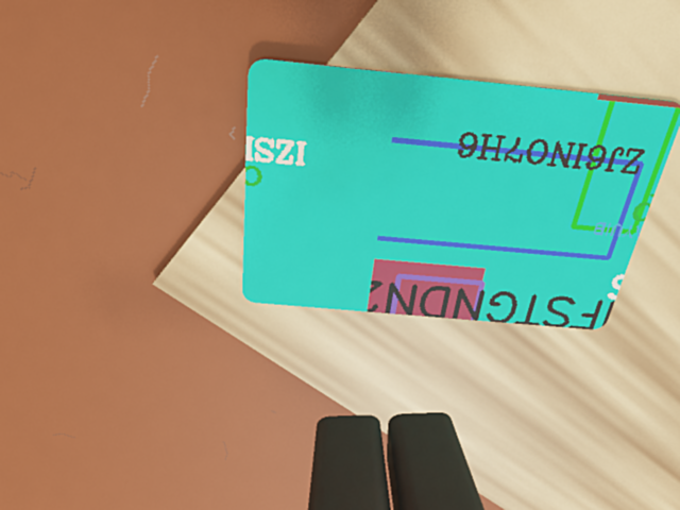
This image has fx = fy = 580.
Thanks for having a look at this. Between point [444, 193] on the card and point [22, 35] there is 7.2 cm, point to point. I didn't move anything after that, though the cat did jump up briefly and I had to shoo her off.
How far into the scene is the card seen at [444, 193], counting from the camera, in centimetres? 10 cm
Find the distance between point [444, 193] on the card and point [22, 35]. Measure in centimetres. 7.2 cm
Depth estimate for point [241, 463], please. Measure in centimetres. 13.2 cm
